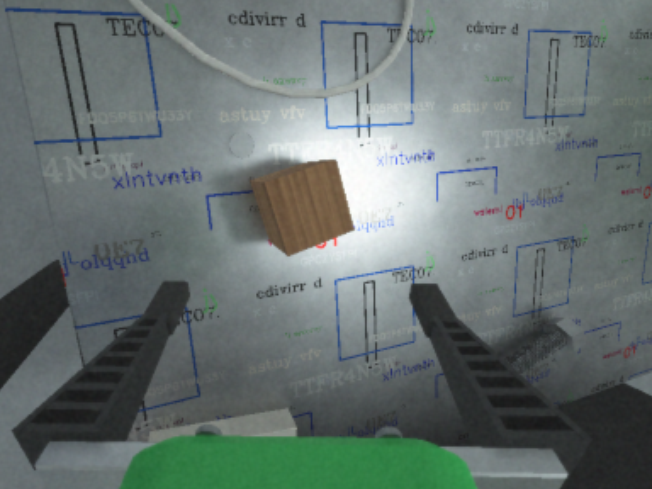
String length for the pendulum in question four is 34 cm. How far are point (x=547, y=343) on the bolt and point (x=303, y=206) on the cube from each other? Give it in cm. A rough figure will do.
32
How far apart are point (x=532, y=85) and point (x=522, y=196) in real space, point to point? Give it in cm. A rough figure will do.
10
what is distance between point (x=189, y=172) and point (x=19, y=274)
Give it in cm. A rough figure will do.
76
